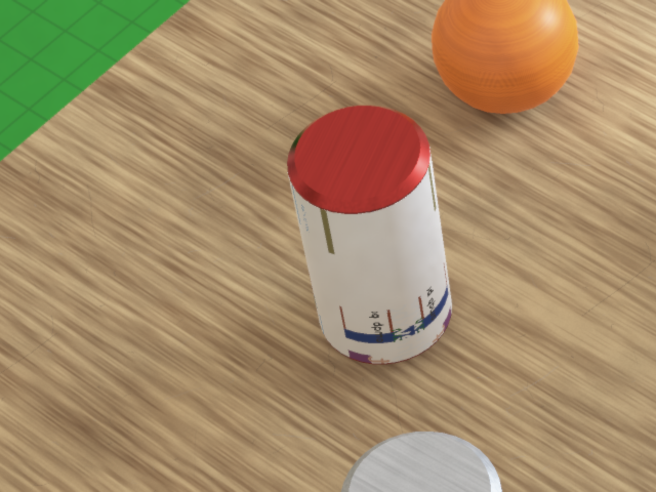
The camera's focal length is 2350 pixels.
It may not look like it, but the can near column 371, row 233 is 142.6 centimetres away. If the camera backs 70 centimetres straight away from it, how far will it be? 212.6 centimetres
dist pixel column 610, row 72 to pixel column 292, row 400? 35 centimetres
